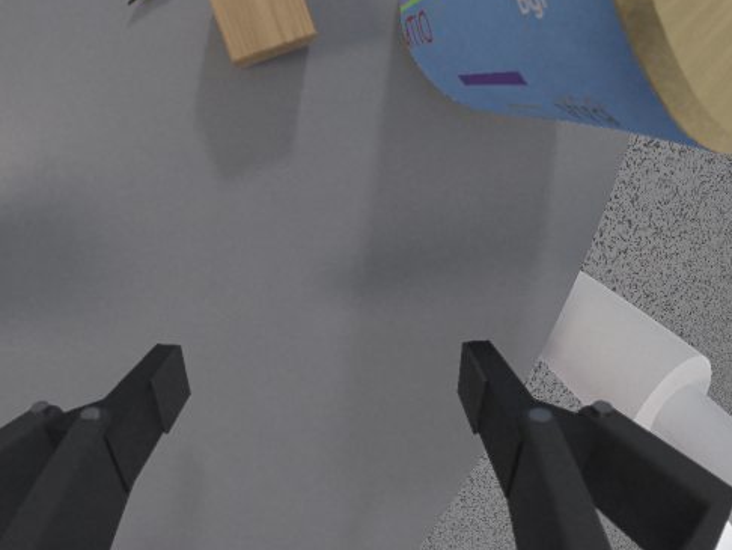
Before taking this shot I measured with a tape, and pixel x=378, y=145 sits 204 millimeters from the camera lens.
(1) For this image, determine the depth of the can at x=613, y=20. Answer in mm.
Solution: The depth is 67 millimeters.
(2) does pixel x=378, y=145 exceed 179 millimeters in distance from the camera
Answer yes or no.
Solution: yes
